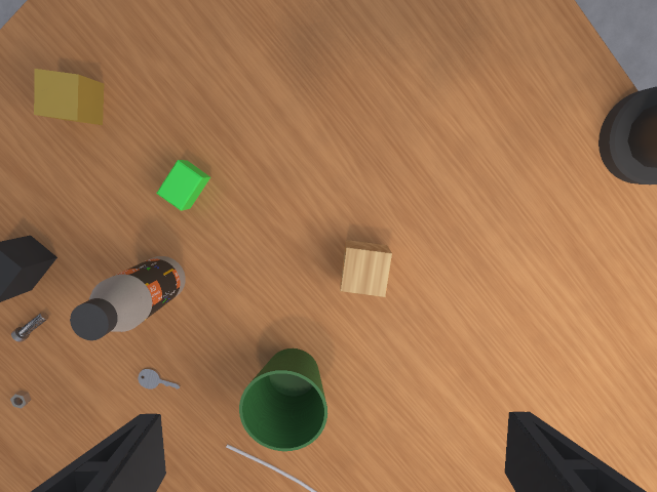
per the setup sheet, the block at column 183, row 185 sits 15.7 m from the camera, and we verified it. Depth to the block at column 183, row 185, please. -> I think there's been a mix-up: it looks like 15.7 inches, not 15.7 m.
